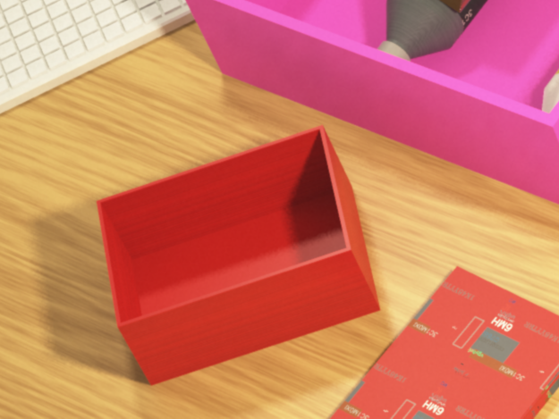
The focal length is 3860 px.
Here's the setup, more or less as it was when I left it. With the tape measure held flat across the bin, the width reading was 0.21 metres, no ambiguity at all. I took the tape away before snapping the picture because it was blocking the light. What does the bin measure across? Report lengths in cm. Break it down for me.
Real size = 21.0 cm (your figure)
No estimate is needed, so the answer is 21.0 cm.
